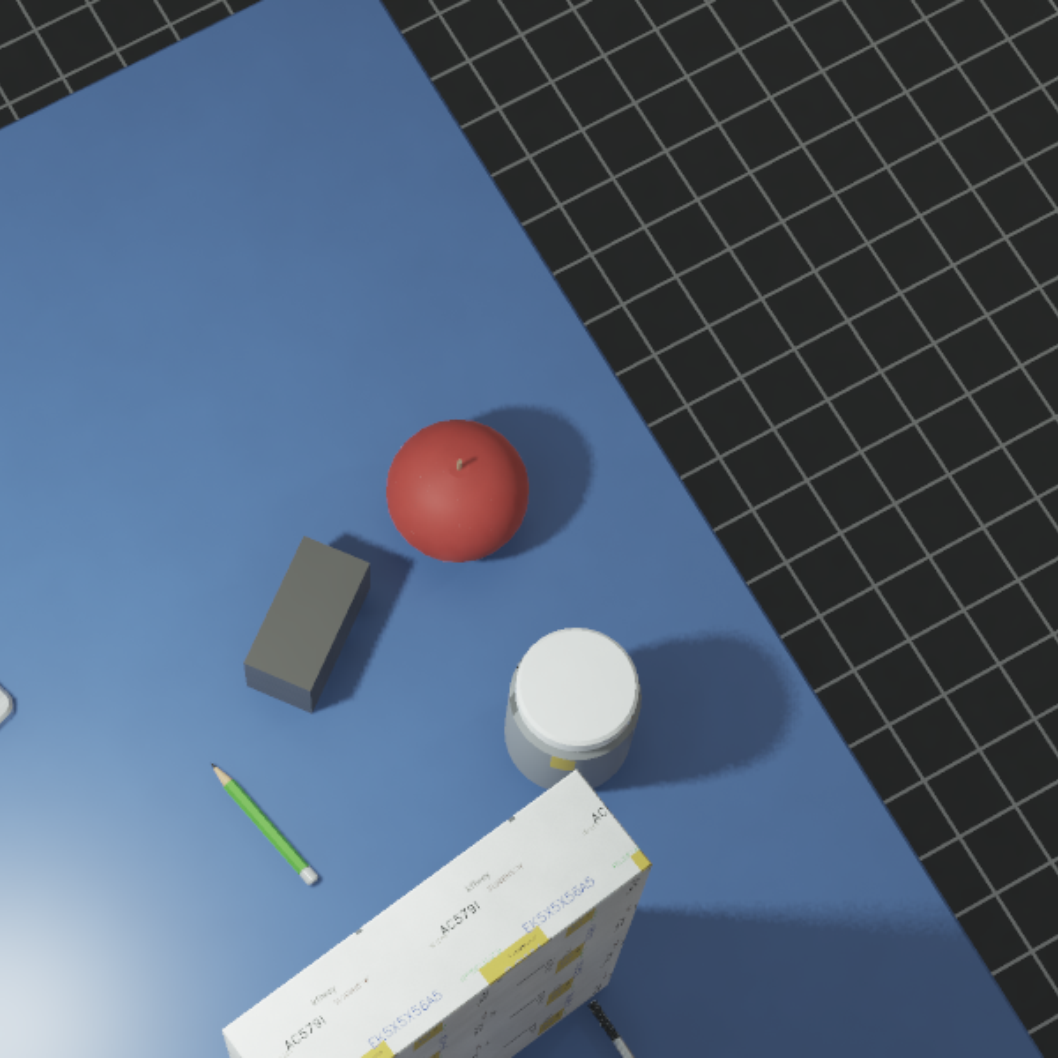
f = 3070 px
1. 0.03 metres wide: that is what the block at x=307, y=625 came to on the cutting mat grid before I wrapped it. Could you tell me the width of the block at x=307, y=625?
0.03 metres
